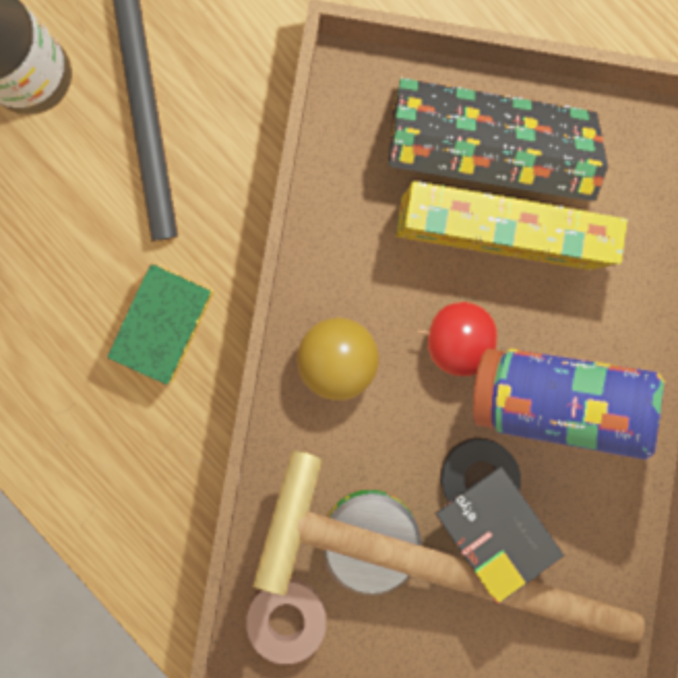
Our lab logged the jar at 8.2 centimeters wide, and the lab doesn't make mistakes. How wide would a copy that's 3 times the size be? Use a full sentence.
It works out to 24.6 centimeters.

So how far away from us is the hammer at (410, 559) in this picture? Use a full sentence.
The depth of the hammer at (410, 559) is 114.2 centimeters.

